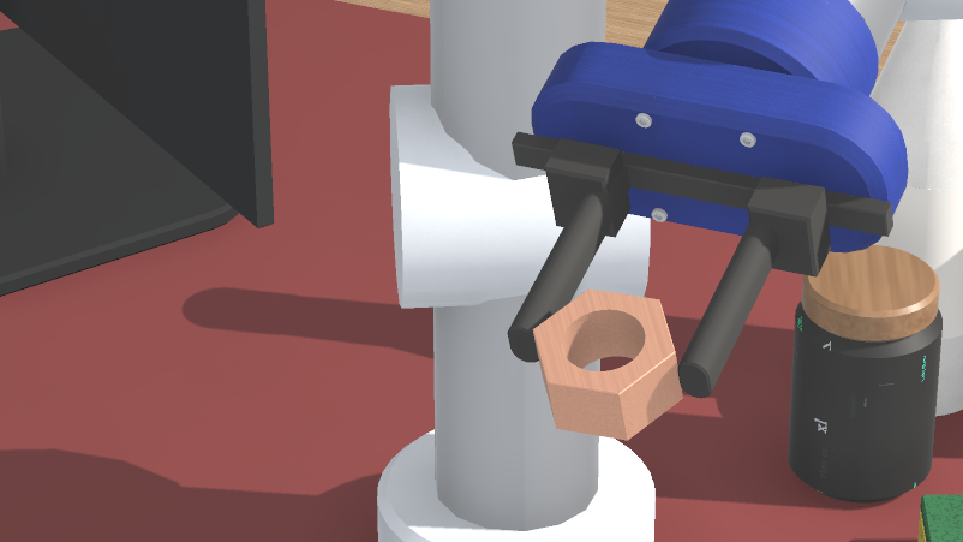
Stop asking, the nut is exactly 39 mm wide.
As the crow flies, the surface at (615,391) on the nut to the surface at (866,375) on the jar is 454 mm.
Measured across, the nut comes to 39 mm.
